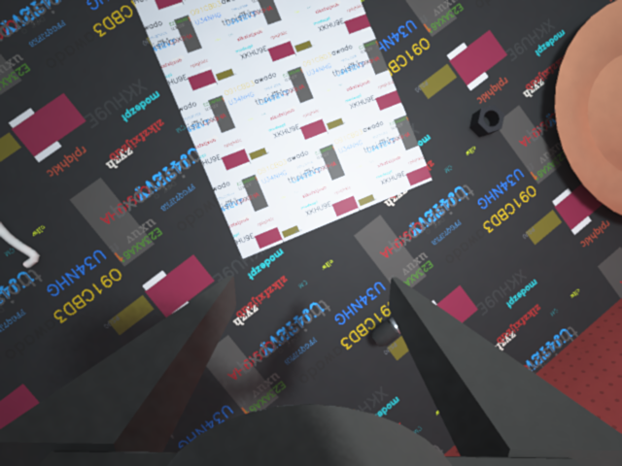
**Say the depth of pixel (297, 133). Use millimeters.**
around 267 mm

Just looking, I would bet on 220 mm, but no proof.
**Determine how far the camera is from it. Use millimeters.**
around 267 mm

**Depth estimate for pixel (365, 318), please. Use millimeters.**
around 271 mm

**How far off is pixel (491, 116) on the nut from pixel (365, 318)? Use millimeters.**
around 247 mm

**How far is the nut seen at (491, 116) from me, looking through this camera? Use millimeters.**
around 277 mm

